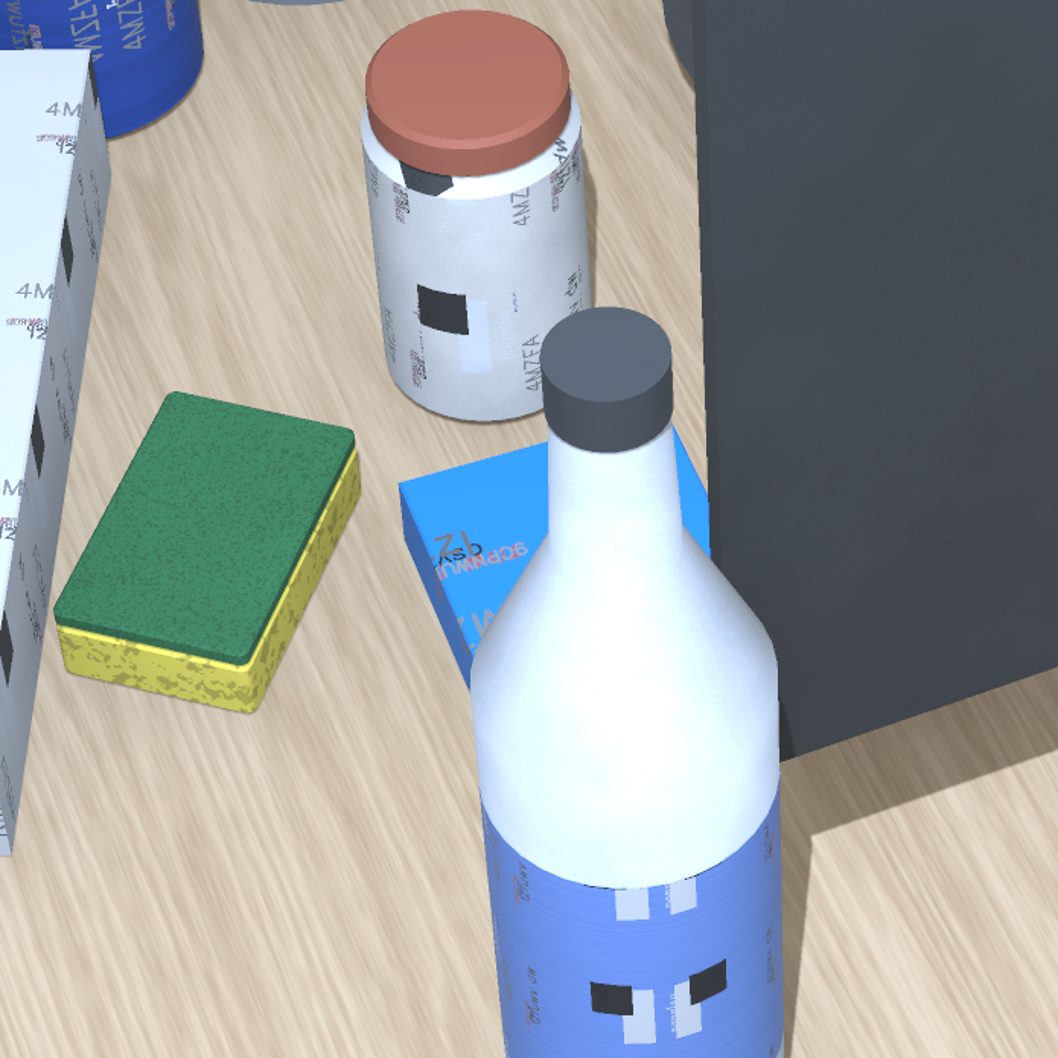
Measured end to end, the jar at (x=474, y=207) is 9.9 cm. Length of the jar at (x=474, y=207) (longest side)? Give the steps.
Actual size = 9.9 cm (from the question)
No estimate is needed, so the answer is 9.9 cm.
